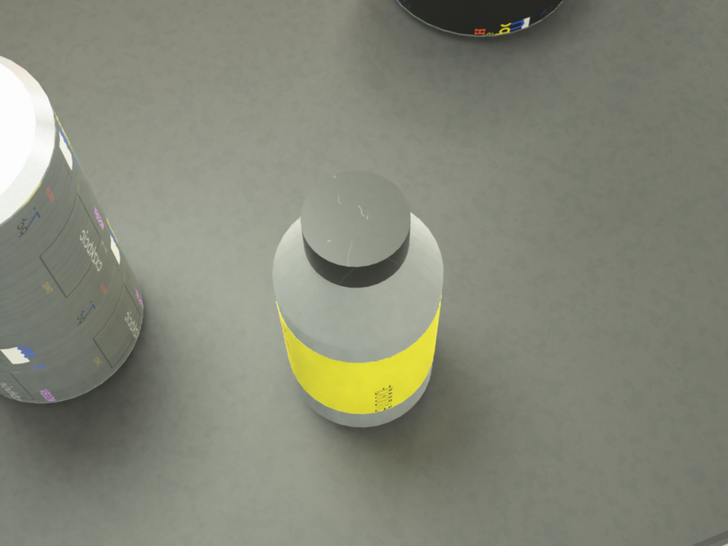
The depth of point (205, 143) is 0.413 meters.
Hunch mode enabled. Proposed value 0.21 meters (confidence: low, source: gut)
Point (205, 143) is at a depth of 0.413 meters.
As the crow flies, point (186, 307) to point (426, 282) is 0.12 meters.
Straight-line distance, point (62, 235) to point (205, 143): 0.132 meters.
